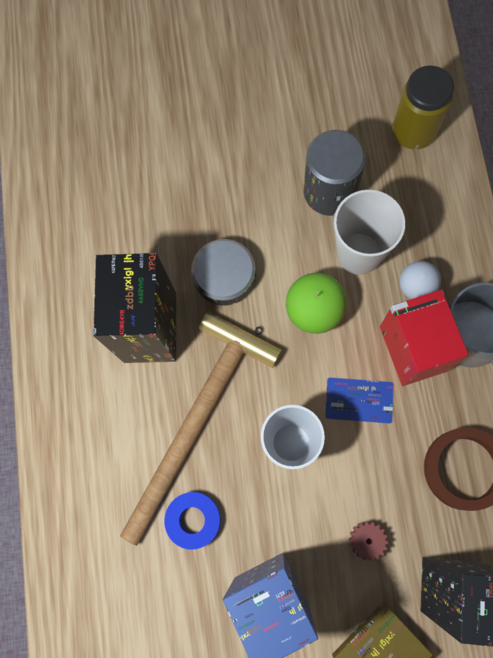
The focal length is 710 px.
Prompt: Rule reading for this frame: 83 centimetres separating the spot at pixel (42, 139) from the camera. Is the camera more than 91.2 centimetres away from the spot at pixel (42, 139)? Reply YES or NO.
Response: NO.

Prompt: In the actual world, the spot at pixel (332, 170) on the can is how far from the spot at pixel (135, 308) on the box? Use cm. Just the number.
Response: 24.3

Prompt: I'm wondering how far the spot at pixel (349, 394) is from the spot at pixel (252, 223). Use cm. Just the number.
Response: 21.7

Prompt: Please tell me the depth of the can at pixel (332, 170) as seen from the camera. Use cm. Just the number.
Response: 70.9

